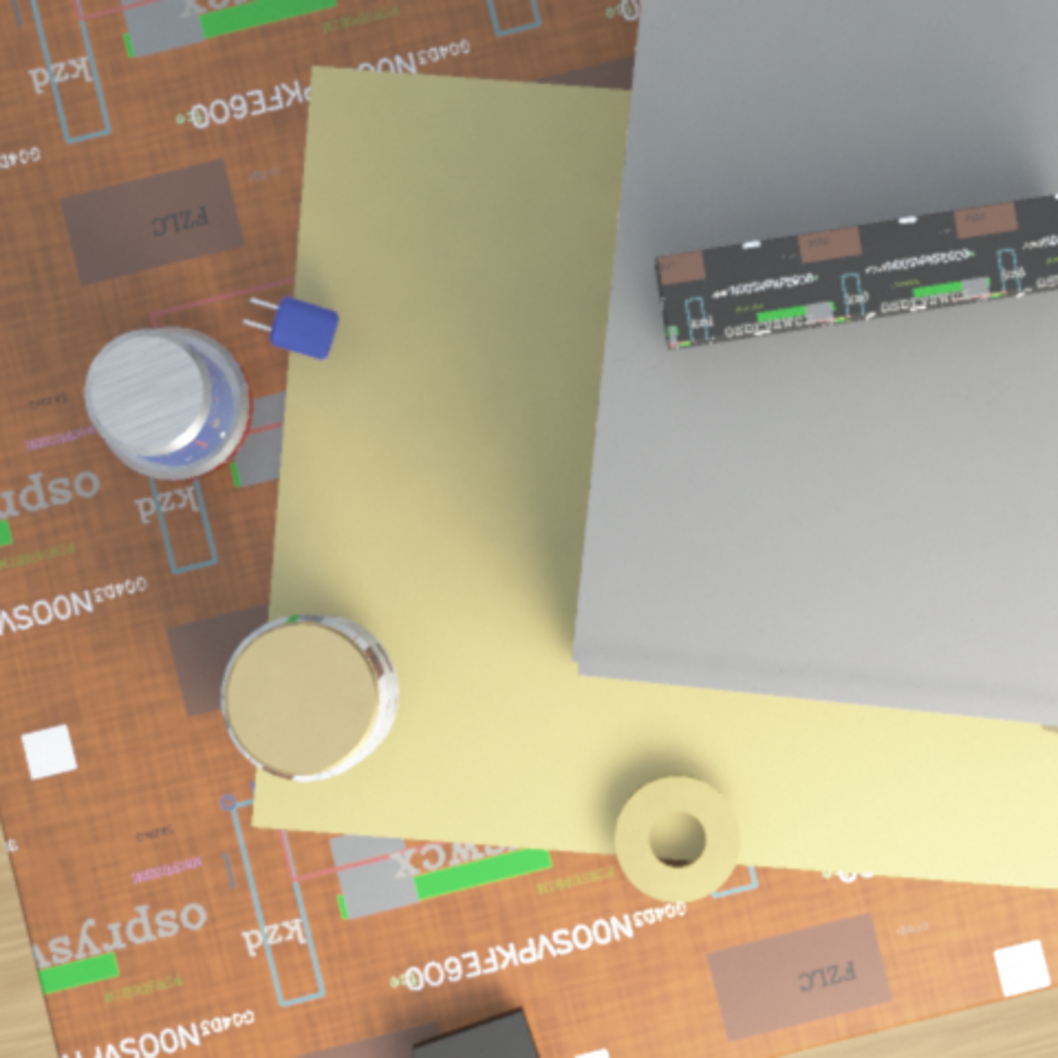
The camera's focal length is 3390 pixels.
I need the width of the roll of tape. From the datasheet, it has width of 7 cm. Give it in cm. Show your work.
True span = 7.0 cm (as stated)
So the width is 7.0 cm.
